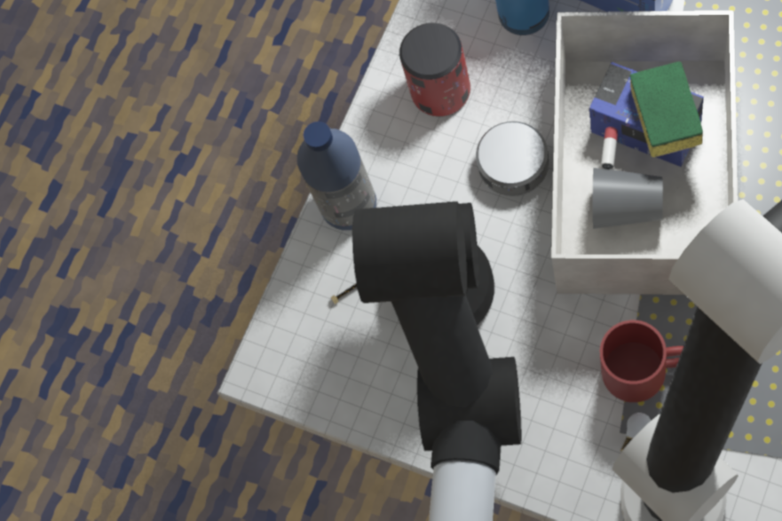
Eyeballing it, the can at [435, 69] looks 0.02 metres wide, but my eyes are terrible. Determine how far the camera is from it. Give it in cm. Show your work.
True span ≈ 7.1 cm
Opposite edges: (405, 77), (465, 62)
Span in pixels = √((465 - 405)² + (77 - 62)²) = 62 px
Focal length ≈ 1620 px
Distance from the camera = focal length · true span / span in pixels = 1620 · 7.1 / 62 = 185.5 cm
